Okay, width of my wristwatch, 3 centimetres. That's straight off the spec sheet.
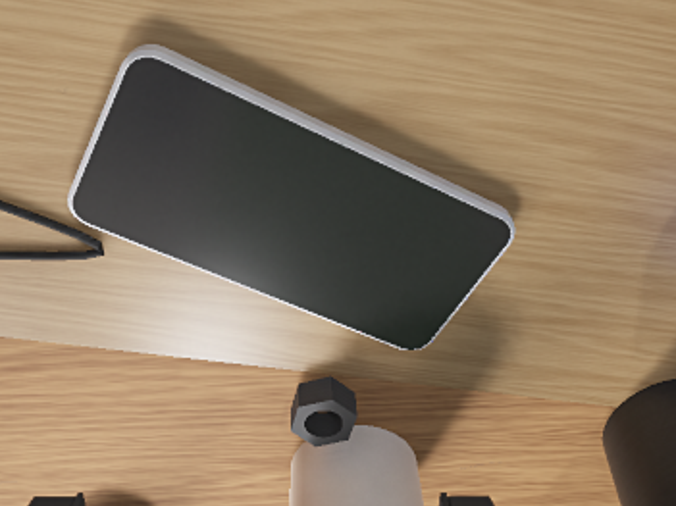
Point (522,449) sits 34 centimetres from the camera.
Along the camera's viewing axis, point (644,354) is 31 centimetres out.
